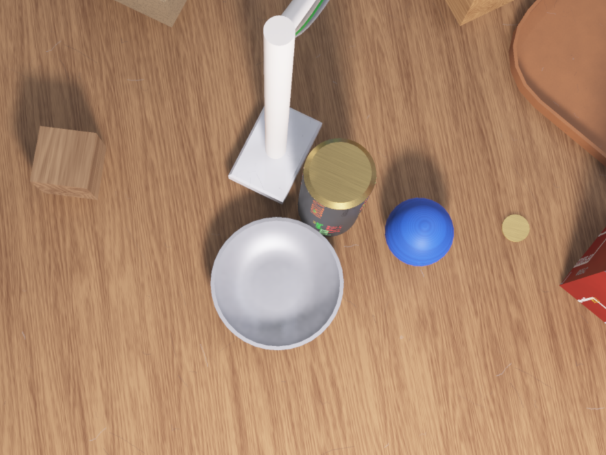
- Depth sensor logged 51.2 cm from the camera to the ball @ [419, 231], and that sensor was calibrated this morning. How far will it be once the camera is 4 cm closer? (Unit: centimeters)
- 47.2 cm
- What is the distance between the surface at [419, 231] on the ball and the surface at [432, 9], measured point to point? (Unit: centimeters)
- approximately 15.9 cm
